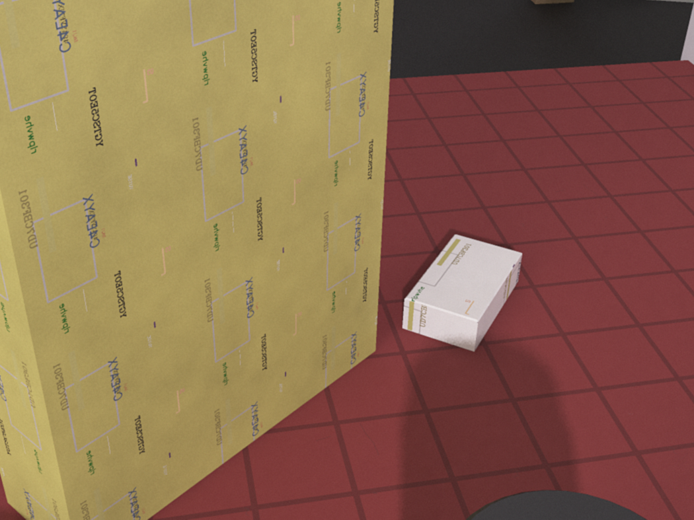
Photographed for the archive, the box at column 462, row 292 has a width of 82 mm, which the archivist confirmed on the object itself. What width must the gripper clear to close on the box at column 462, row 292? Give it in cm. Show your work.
Actual size ≈ 8.2 cm (given)
No estimate is needed, so the answer is 8.2 cm.
